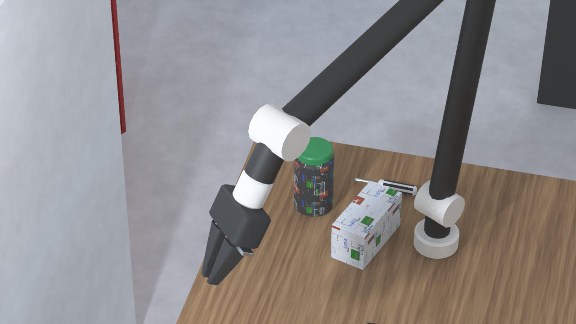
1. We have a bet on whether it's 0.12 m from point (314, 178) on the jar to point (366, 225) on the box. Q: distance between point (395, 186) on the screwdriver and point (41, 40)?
0.68 m
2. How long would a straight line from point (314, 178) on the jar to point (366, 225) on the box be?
0.13 m
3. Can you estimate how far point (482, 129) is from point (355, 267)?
1.41 m
